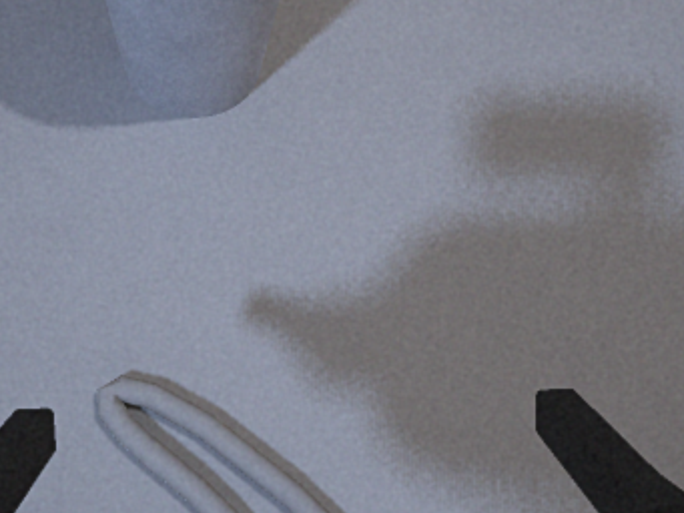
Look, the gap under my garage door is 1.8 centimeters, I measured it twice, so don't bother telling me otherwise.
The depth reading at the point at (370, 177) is 25.1 centimeters.
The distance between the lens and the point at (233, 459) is 20.2 centimeters.
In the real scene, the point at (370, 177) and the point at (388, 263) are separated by 3.1 centimeters, point to point.
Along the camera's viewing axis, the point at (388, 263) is 23.9 centimeters out.
